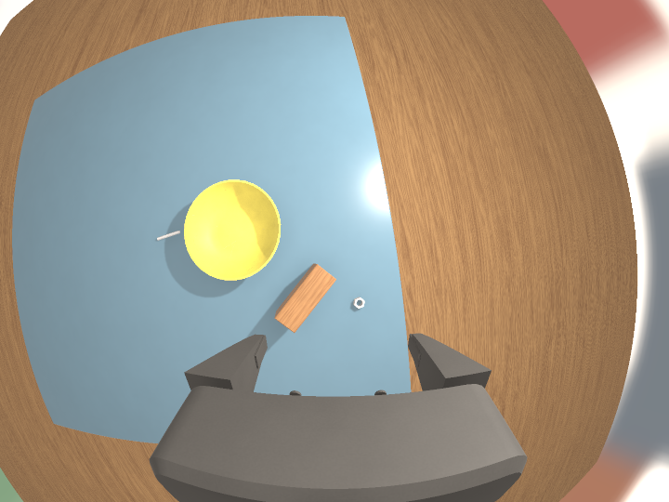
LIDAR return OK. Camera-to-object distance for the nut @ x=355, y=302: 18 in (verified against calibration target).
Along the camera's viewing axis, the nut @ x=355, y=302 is 18 in out.
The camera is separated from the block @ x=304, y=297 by 15 in.
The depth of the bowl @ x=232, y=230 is 17 in.
